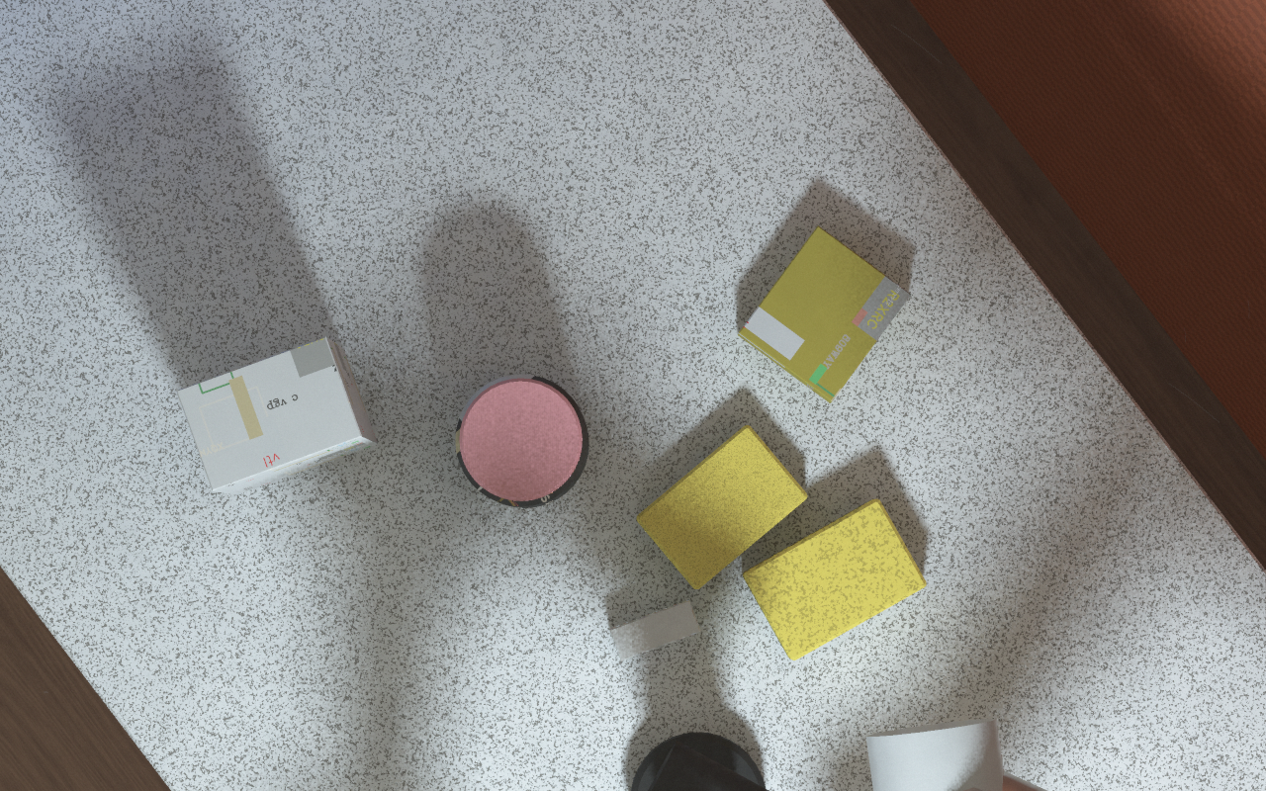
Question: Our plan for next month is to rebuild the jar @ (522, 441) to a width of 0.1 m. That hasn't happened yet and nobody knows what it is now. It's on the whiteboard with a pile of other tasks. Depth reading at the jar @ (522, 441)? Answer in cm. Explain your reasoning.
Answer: Actual size ≈ 8.4 cm
Edges: (475, 394), (570, 489)
Apparent size = √((570 − 475)² + (489 − 394)²) = 134 px
Focal length ≈ 4190 px
Depth = focal length × actual size ÷ apparent size = 4190 × 8.4 ÷ 134 = 262.7 cm
